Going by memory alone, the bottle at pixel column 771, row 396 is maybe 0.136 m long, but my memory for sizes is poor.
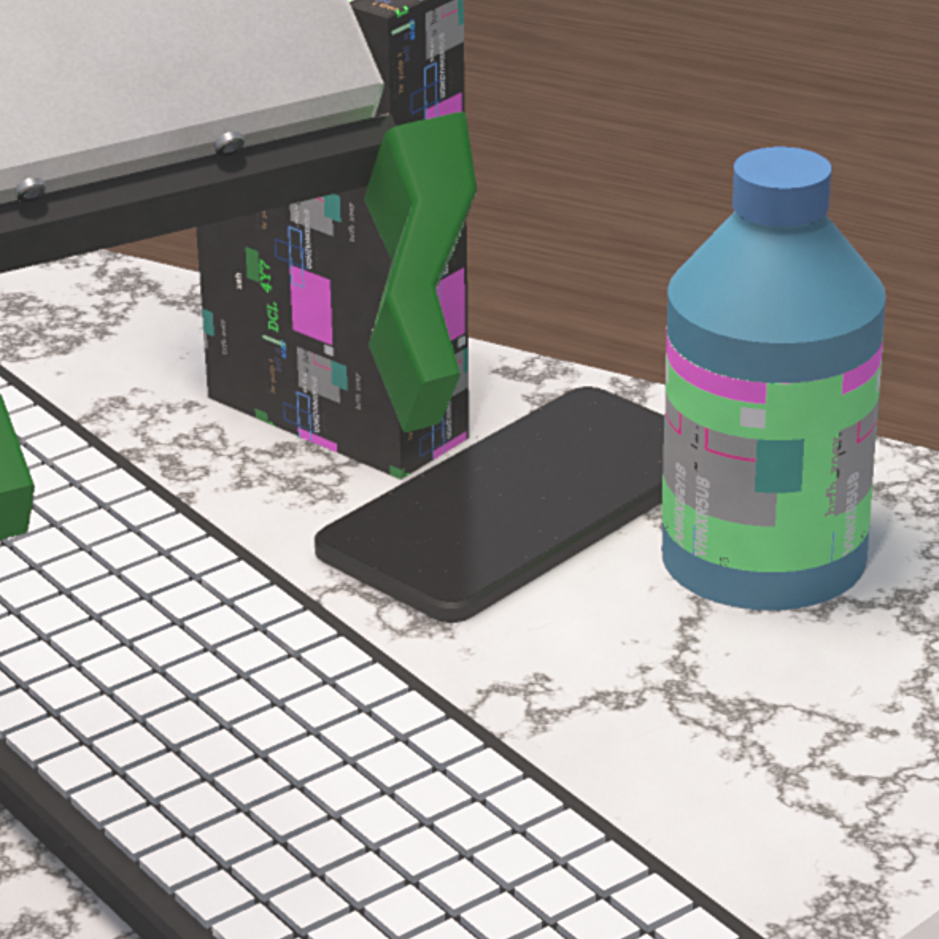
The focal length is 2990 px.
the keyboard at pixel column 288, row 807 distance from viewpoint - 0.868 m.
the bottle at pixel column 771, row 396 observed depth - 0.935 m.
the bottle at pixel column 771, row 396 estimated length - 0.15 m.
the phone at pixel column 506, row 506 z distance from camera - 1.023 m.
